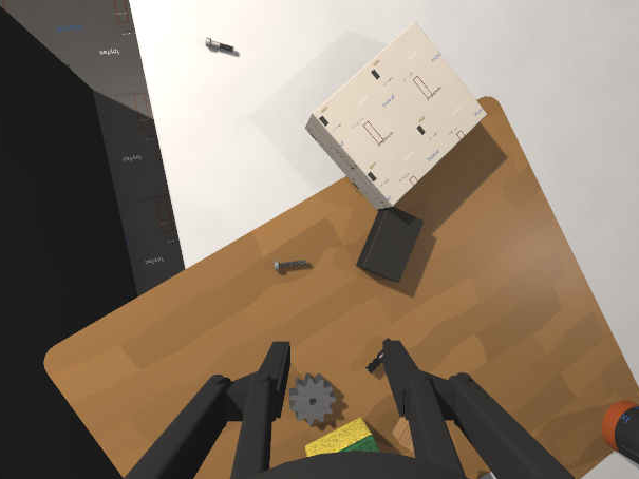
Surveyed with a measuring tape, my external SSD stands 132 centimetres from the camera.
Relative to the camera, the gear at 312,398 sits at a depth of 35 centimetres.
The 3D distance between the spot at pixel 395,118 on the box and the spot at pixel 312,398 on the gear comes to 27 centimetres.
